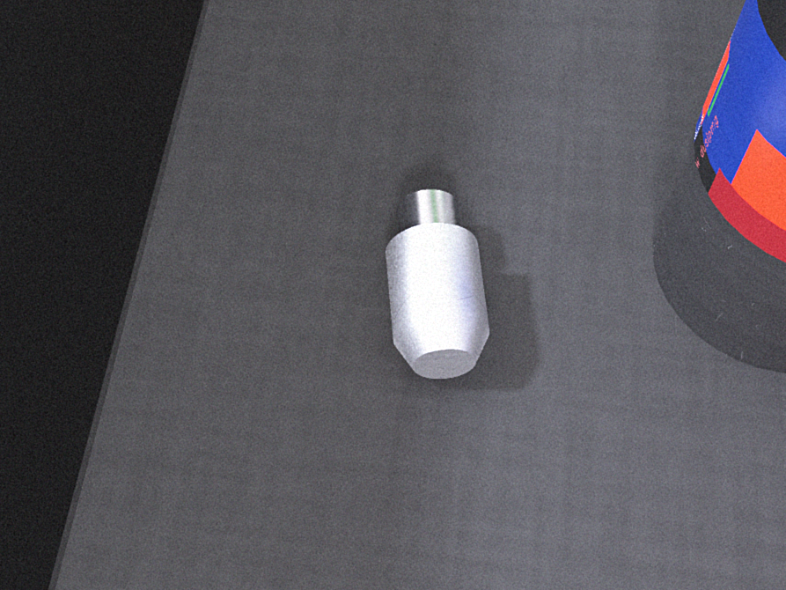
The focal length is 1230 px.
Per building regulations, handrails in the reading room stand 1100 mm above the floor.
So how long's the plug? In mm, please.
Approximately 45 mm
